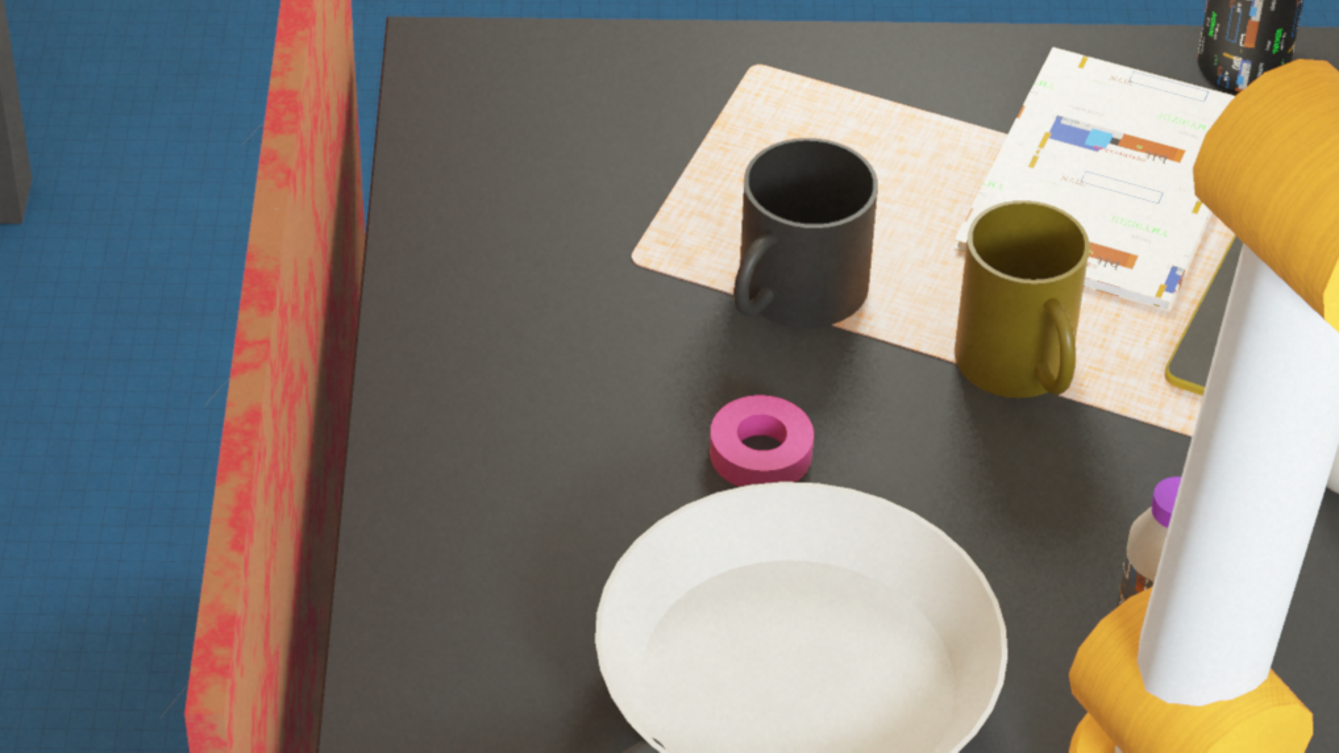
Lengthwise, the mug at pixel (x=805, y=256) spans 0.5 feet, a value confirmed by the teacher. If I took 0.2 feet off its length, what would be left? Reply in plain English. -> Going by the figure you gave, it's 0.3 feet.
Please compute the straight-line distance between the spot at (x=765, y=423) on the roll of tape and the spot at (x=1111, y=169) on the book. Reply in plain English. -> 1.4 feet
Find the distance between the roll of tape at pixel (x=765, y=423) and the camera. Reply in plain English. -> The depth is 8 feet.
